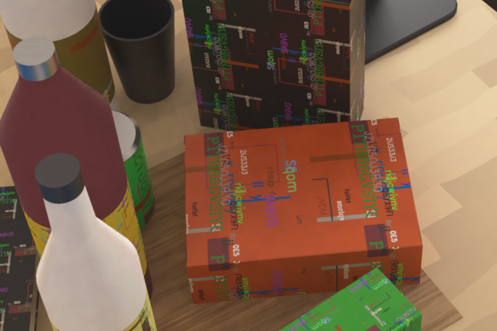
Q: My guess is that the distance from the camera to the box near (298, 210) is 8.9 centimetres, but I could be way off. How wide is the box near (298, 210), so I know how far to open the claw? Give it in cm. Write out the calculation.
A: Distance ≈ 101.2 cm
Opposite edges: (185, 220), (413, 199)
Size in pixels = √((413 − 185)² + (220 − 199)²) = 229 px
Focal length ≈ 1110 px
Physical size = distance × size in pixels / focal length = 101.2 × 229 / 1110 = 20.9 cm
